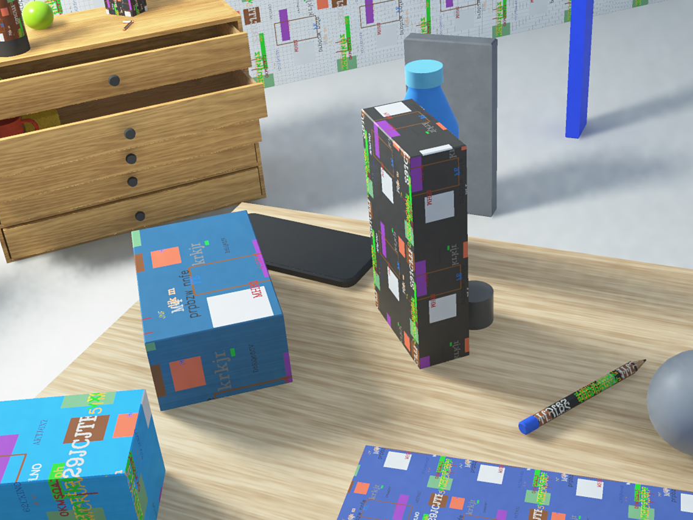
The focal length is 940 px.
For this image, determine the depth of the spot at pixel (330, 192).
Depth: 273.9 centimetres.

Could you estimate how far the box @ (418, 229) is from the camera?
It's about 63 centimetres away.

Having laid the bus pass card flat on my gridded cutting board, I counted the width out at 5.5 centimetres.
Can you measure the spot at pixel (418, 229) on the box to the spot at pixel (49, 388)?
approx 30.4 centimetres

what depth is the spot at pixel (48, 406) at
Looks like 57.8 centimetres.

